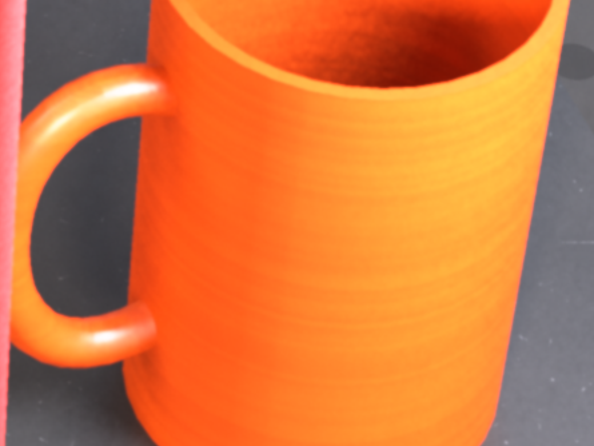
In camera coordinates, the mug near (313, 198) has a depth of 68.2cm.
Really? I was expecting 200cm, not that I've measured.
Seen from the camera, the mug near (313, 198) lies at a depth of 68.2cm.
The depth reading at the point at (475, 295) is 71.4cm.
